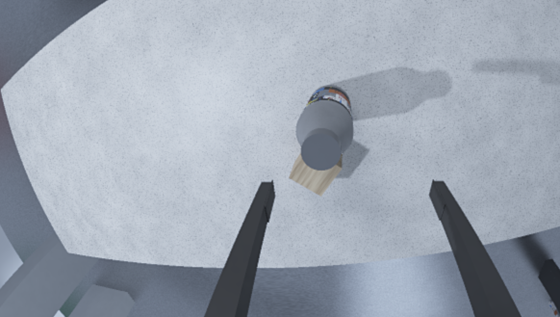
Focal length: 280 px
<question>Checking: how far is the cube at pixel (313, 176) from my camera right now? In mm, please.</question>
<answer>~336 millimeters</answer>
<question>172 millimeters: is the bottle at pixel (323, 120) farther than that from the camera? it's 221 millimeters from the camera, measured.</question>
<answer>yes</answer>
